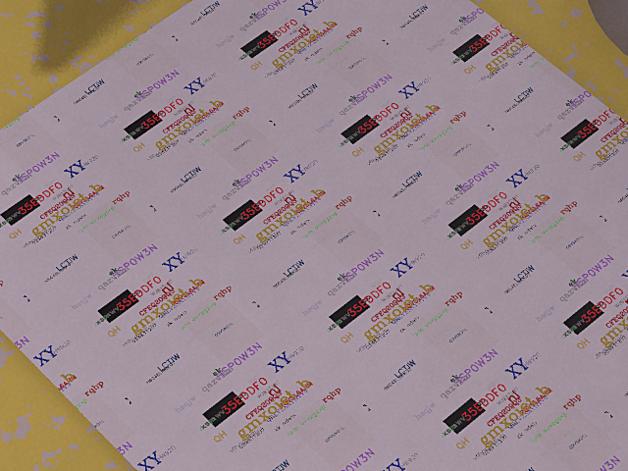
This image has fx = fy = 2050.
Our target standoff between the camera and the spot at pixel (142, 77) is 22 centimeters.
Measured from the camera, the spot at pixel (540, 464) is 63 centimeters away.
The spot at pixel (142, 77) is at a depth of 73 centimeters.
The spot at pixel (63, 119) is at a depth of 72 centimeters.
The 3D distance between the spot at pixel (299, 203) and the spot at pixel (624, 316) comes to 12 centimeters.
